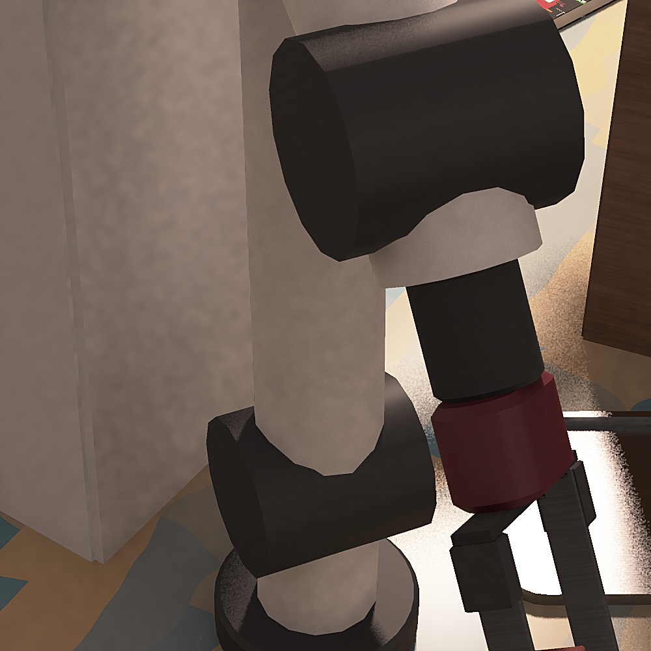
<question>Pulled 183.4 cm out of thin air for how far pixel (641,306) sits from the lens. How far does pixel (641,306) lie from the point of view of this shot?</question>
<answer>It's about 157.8 cm away.</answer>
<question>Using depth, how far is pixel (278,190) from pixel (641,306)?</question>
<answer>Approximately 53.5 cm.</answer>
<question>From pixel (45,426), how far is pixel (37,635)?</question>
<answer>That's roughly 14.5 cm.</answer>
